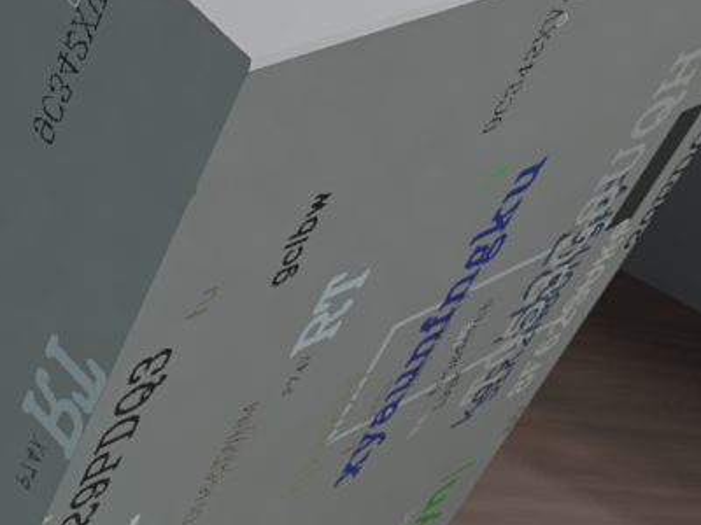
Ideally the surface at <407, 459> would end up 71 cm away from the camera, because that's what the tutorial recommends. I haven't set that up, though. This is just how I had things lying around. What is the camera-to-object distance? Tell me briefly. 34.9 cm, roughly.
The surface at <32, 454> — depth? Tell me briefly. Roughly 24.5 cm.
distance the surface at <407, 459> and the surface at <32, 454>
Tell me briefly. Roughly 11.6 cm in a straight line.
